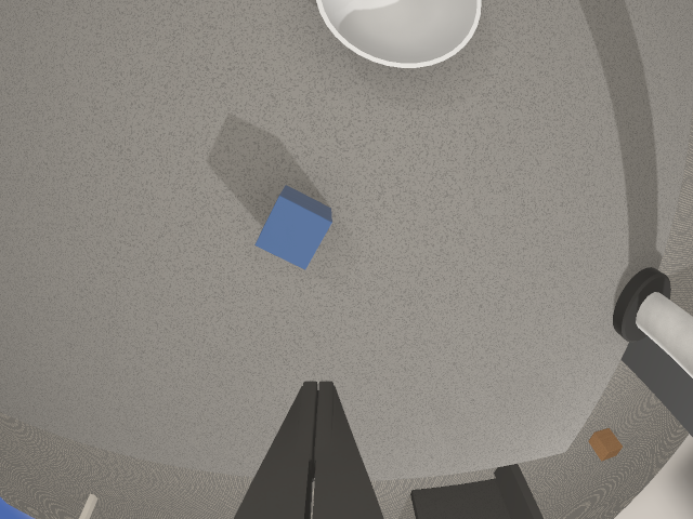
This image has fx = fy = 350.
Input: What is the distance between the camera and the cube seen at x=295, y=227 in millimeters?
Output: 218 mm
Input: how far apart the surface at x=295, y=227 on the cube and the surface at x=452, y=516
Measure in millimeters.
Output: 2312 mm
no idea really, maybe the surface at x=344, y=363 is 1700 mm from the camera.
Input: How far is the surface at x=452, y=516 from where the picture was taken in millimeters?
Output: 1712 mm
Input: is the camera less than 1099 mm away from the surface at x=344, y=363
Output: yes
